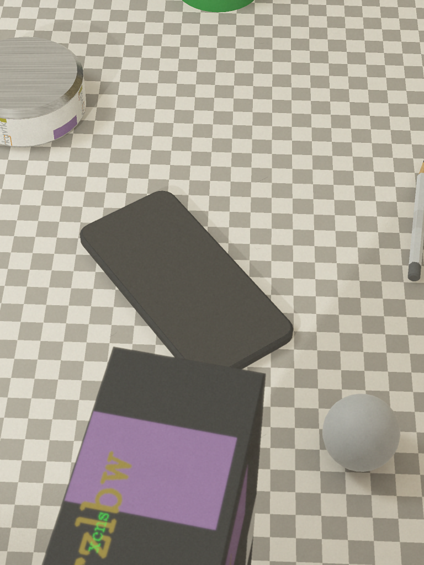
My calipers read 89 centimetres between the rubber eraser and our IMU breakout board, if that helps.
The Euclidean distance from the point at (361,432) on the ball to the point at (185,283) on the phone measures 16.3 centimetres.
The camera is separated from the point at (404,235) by 78.6 centimetres.
